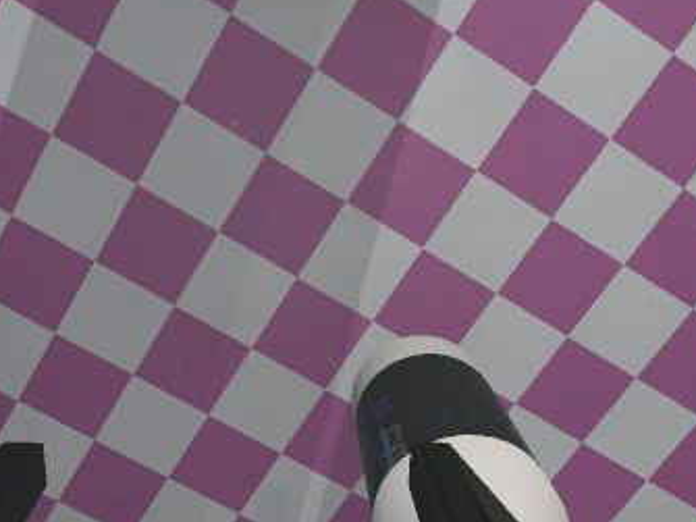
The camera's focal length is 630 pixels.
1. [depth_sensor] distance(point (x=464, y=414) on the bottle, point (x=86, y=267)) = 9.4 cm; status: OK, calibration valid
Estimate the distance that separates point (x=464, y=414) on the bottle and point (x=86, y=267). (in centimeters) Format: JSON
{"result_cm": 9.4}
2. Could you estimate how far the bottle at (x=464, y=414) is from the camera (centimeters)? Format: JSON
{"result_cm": 12.6}
